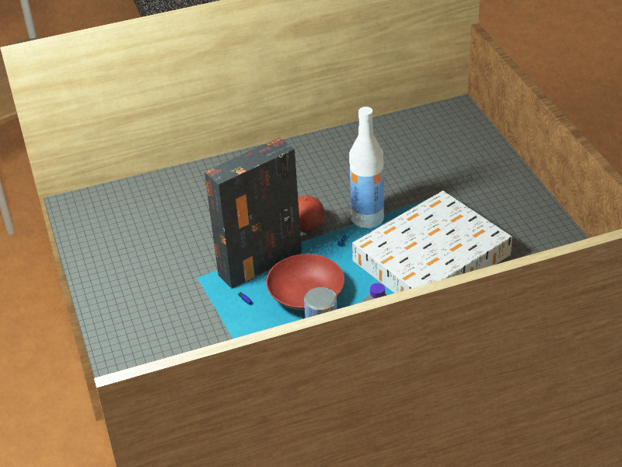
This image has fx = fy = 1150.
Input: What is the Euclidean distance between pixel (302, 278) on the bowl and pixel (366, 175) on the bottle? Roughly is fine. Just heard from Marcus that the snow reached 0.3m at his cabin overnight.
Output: 0.3m.
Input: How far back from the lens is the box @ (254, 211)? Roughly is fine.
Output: 2.4m.
